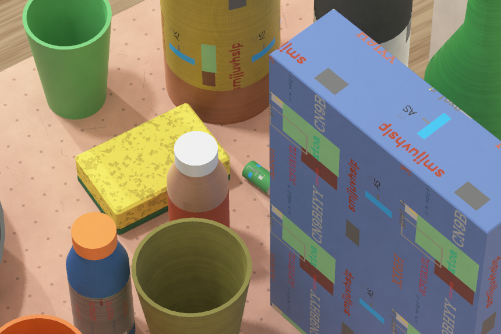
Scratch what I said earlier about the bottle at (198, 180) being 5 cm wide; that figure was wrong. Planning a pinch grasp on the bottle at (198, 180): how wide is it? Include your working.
Distance: about 152.1 cm
Opposite edges: (166, 181), (227, 179)
Size in pixels = sqrt((227 - 166)^2 + (181 - 179)^2) = 61 px
Focal length: about 2200 px
Physical size = distance * size in pixels / focal length = 152.1 * 61 / 2200 = 4.2 cm
